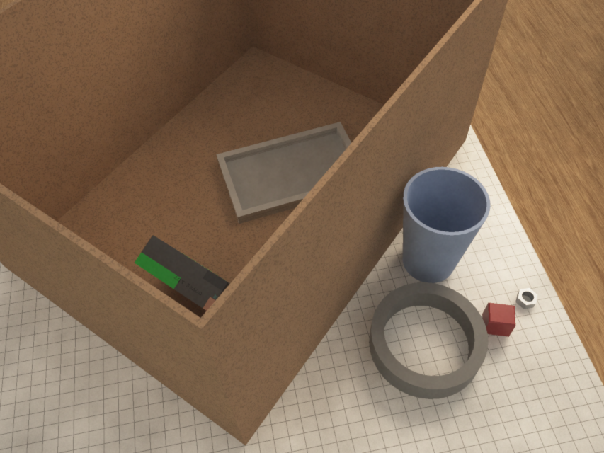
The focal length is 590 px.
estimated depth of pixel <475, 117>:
160.8cm
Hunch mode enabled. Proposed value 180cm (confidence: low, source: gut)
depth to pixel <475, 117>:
160.8cm
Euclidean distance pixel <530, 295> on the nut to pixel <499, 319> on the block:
5.6cm
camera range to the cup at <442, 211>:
54.6cm
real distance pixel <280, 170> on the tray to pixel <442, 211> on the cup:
18.2cm
